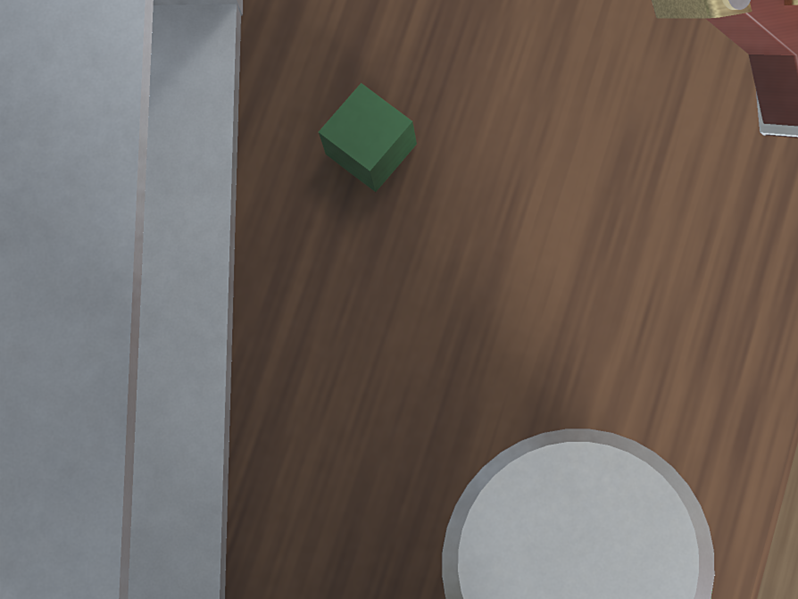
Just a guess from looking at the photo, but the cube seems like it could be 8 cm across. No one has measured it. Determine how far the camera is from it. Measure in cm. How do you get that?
True size ≈ 2.7 cm
Opposite edges: (335, 112), (401, 162)
Size in the image = √((401 − 335)² + (162 − 112)²) = 83 px
Focal length ≈ 1910 px
Distance = focal length × true size ÷ size in the image = 1910 × 2.7 ÷ 83 = 62.1 cm
